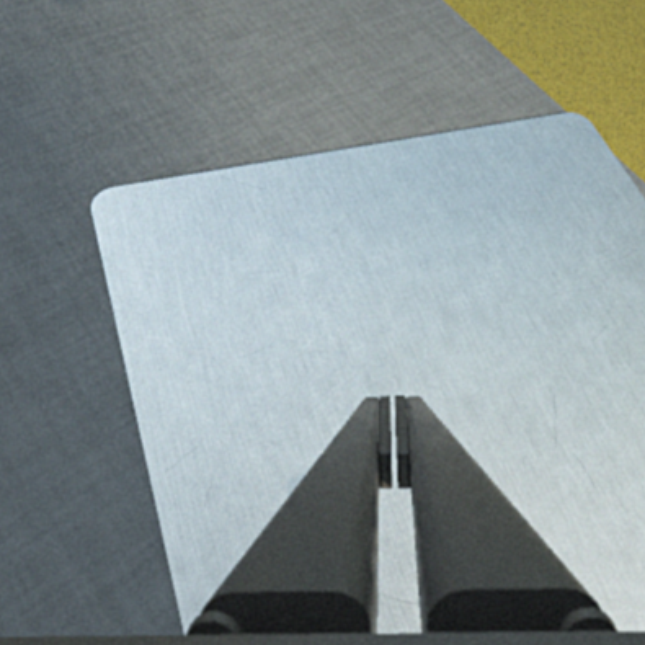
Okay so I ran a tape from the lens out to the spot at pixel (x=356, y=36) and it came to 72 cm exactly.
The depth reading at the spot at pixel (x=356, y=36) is 72 cm.
